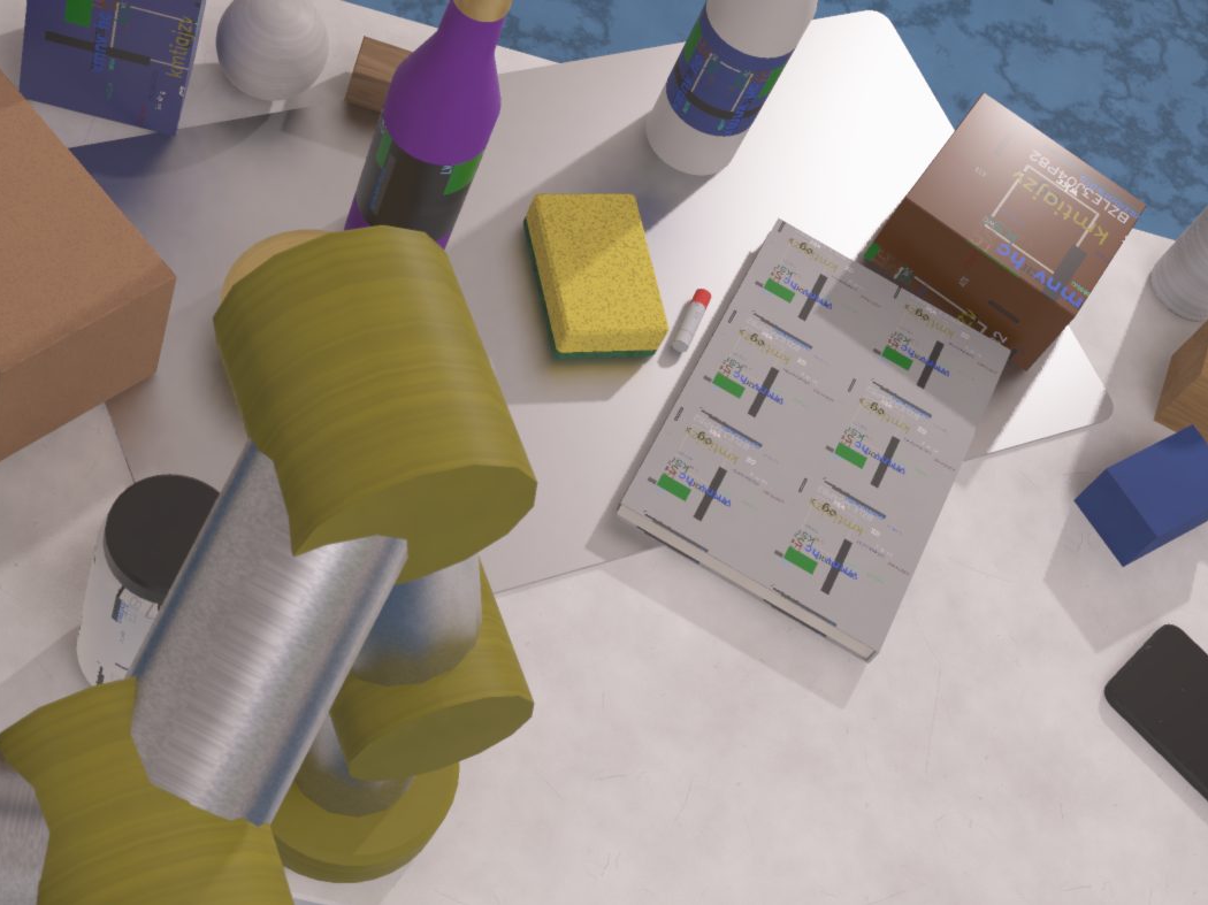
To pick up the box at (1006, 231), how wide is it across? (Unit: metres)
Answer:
0.12 m
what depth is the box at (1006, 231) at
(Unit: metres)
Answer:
1.27 m
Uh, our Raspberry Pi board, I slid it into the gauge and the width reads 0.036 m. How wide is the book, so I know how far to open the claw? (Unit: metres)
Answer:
0.17 m
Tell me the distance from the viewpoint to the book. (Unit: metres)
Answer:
1.21 m
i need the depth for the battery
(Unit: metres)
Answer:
1.24 m
